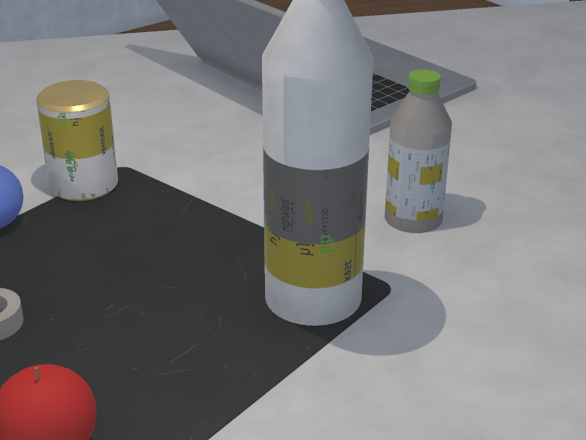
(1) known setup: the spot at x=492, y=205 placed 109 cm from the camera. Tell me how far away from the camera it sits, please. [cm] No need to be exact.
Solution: 109 cm
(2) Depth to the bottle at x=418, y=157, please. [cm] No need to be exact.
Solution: 99 cm
